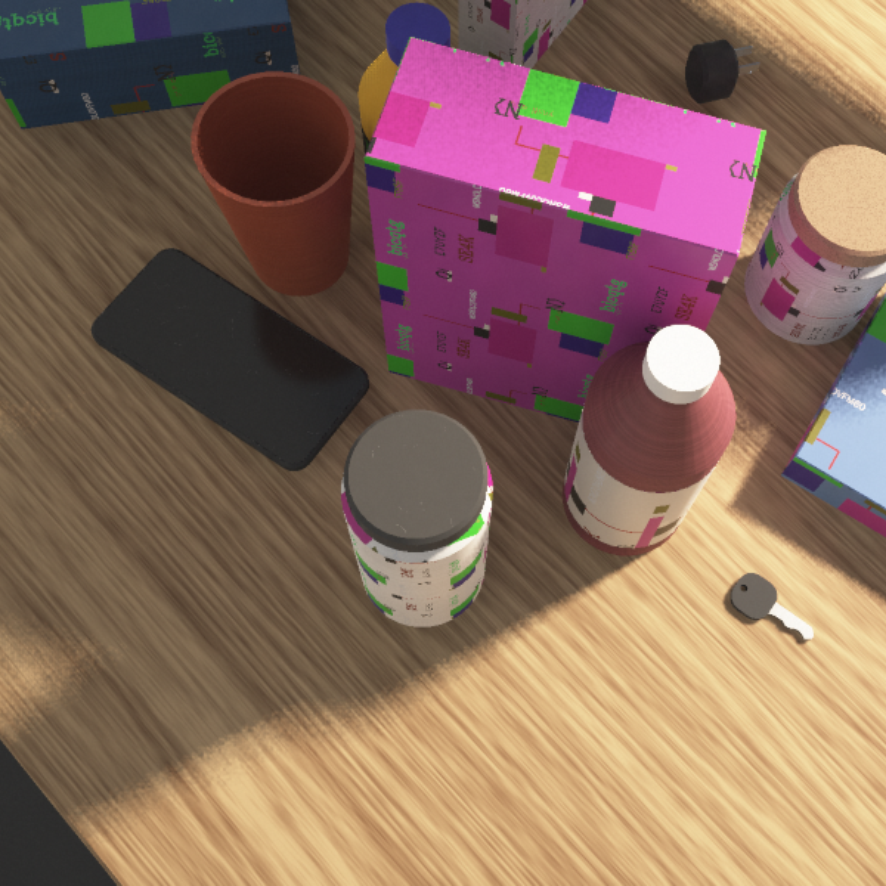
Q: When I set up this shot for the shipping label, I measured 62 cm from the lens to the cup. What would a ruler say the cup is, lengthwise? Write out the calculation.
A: Depth = 62.0 cm (from the question)
Edges: (239, 79), (345, 270)
Size in the image = sqrt((345 - 239)^2 + (270 - 79)^2) = 218 px
Focal length: about 1180 px
True size = depth * size in the image / focal length = 62.0 * 218 / 1180 = 11.5 cm
